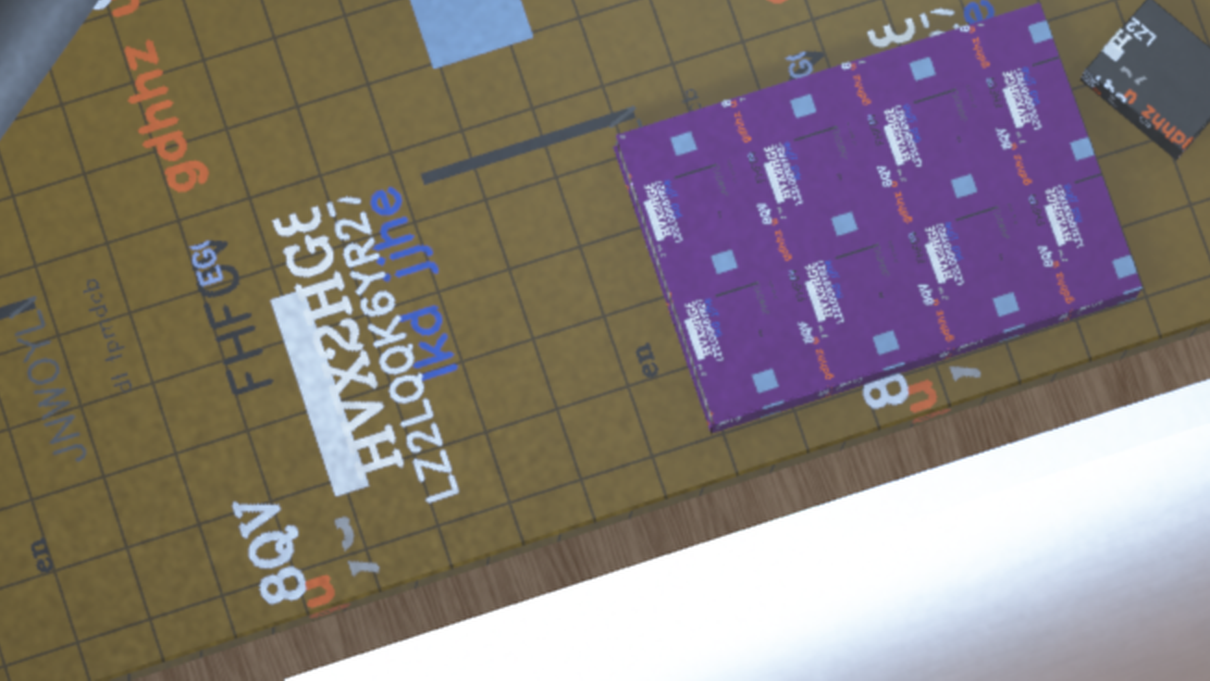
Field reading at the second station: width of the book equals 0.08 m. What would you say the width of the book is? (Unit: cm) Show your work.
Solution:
Physical size = 8.0 cm, as given
Answer: 8.0 cm
